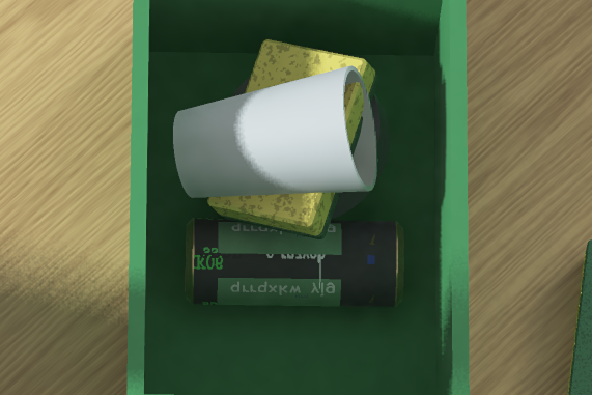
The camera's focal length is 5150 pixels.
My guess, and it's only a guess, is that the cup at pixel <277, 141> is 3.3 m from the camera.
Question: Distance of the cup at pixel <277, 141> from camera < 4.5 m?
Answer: yep

